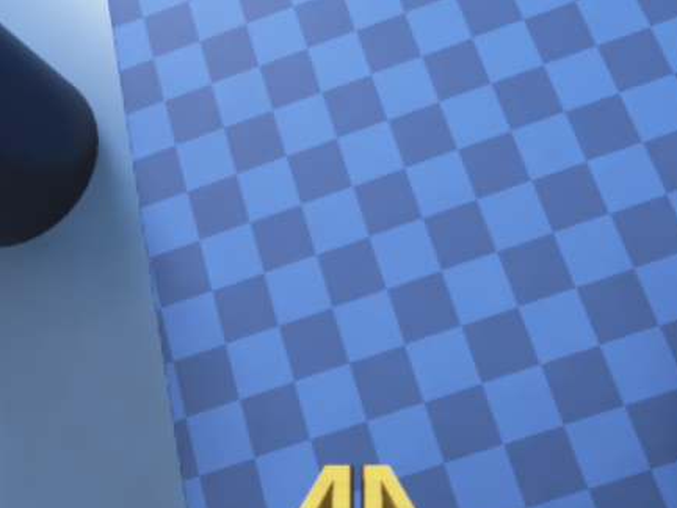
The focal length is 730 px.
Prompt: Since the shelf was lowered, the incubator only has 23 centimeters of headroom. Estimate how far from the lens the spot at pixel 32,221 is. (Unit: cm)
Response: 24.8

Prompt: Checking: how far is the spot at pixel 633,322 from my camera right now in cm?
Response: 21.7

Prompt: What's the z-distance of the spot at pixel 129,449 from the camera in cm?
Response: 23.5

